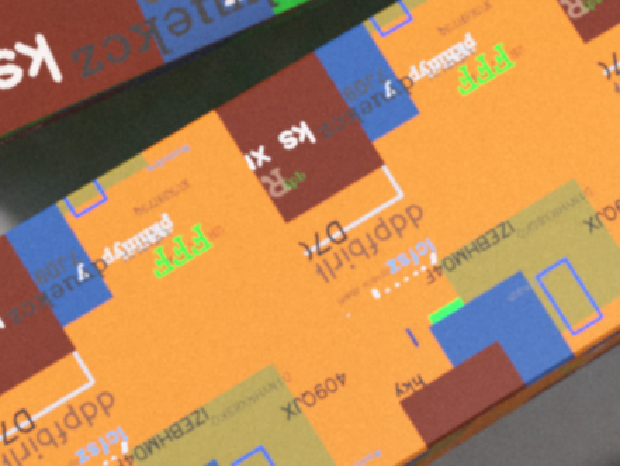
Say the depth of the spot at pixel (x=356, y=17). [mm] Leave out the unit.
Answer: 638
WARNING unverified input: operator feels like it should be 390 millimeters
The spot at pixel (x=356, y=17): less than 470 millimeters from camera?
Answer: No.
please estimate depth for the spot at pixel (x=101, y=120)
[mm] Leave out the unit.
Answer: 627
